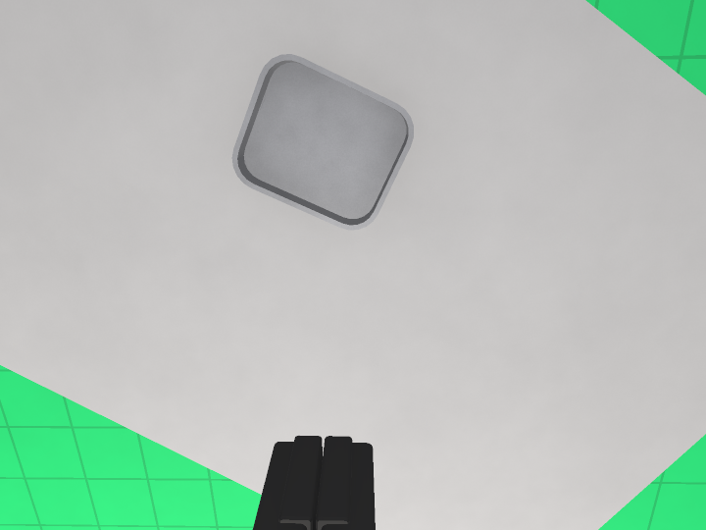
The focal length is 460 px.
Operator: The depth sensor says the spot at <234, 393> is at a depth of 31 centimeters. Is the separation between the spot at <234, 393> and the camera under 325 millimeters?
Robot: Yes
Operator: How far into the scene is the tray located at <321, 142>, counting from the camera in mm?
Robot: 251 millimeters
